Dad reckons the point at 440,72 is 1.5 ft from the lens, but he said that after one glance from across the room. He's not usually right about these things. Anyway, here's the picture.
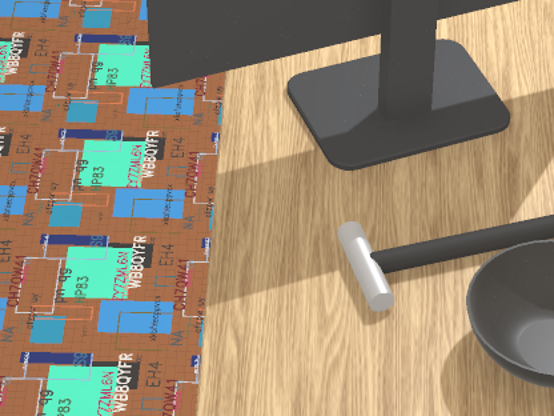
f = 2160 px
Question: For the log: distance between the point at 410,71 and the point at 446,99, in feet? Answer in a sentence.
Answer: My estimate is 0.3 ft.

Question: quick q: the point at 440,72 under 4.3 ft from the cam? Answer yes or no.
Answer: No.

